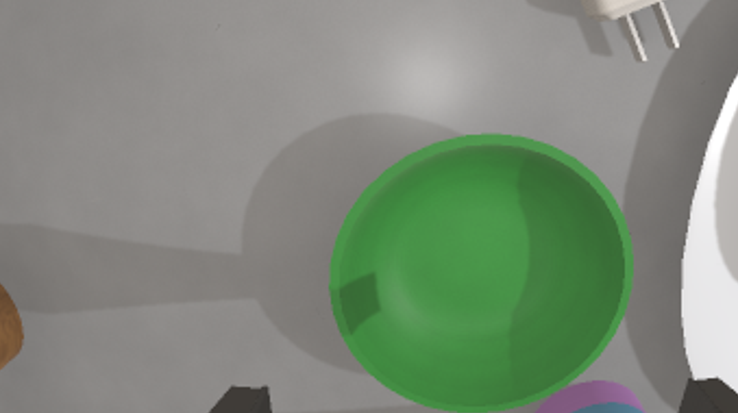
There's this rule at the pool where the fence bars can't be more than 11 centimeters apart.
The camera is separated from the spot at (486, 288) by 17.9 centimeters.
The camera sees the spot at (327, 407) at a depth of 20.4 centimeters.
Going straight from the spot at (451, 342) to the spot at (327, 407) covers 6.1 centimeters.
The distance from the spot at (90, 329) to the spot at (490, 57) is 19.4 centimeters.
